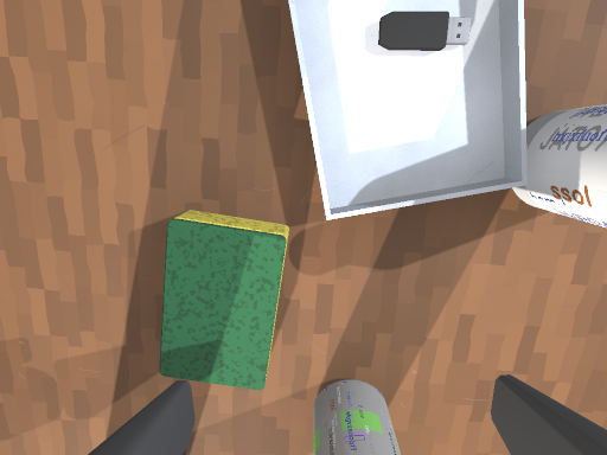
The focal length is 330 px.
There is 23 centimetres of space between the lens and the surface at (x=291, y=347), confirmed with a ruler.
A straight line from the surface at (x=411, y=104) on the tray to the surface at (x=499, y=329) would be 16 centimetres long.
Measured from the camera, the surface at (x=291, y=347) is 23 centimetres away.
